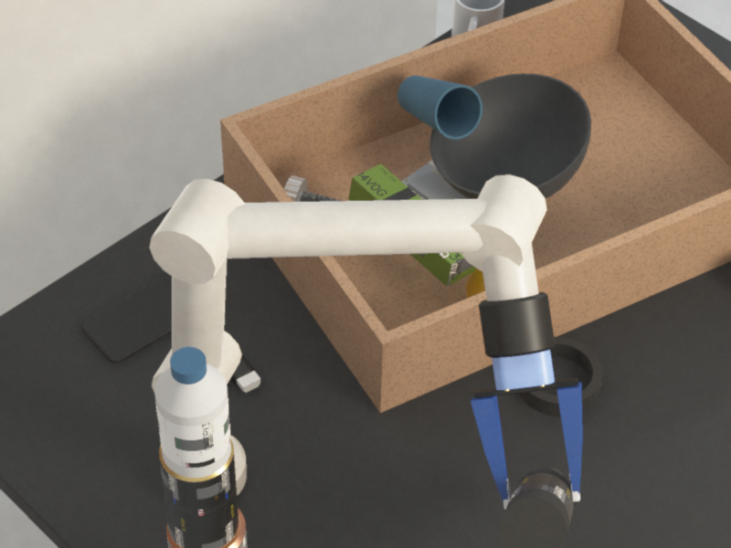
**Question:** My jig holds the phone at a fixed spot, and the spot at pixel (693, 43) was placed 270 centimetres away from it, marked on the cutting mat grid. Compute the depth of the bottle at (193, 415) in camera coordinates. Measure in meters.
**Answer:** It's 1.78 metres away.

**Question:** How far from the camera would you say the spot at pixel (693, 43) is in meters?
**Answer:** Depth: 2.7 metres.

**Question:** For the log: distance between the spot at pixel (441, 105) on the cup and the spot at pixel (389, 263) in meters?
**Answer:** It comes to 0.26 metres.

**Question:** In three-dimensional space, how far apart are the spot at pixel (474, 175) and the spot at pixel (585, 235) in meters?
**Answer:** I get 0.19 metres.

